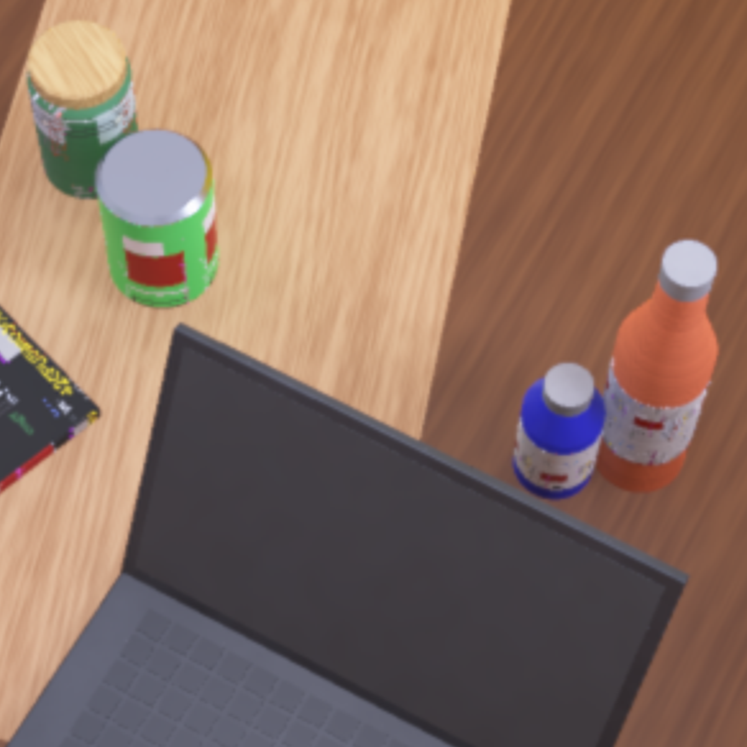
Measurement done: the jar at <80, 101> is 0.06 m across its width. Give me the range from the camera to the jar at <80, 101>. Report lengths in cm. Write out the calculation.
True size = 6.0 cm, as given
Edge pixels: (34, 116), (133, 102)
Apparent size = √((133 - 34)² + (116 - 102)²) = 100 px
Focal length ≈ 2250 px
Depth = focal length × true size / apparent size = 2250 × 6.0 / 100 = 135.0 cm
